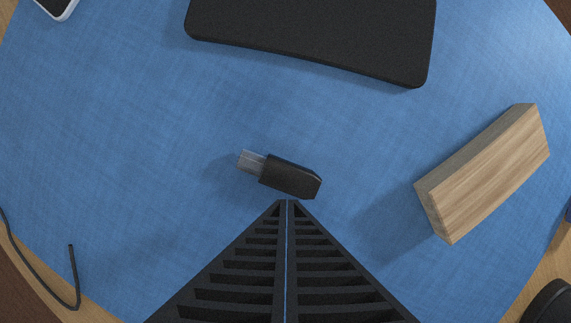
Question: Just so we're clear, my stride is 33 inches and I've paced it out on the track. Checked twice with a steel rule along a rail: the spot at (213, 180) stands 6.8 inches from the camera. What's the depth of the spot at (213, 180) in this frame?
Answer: 6.8 inches

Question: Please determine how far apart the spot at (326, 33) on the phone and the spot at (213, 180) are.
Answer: roughly 4.4 inches

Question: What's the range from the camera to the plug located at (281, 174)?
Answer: roughly 6.2 inches

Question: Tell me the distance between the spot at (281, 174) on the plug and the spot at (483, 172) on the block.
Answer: roughly 5.1 inches

